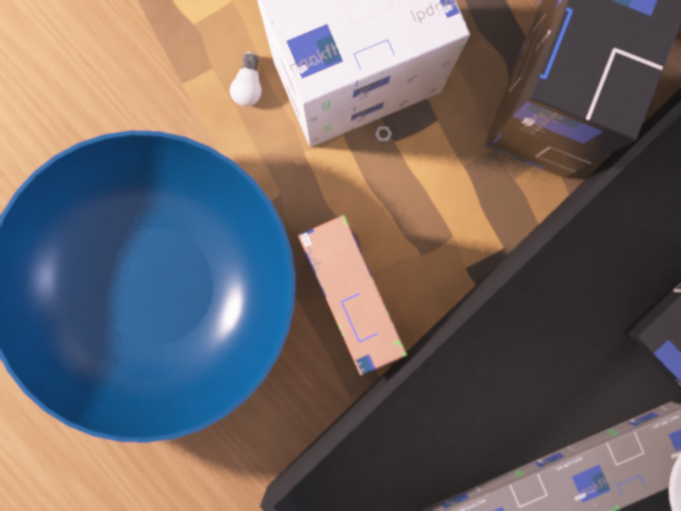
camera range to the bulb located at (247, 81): 0.747 meters
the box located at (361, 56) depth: 0.596 meters
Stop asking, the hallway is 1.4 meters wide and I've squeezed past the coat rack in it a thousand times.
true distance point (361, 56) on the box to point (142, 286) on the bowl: 0.252 meters
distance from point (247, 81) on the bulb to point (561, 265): 0.245 meters
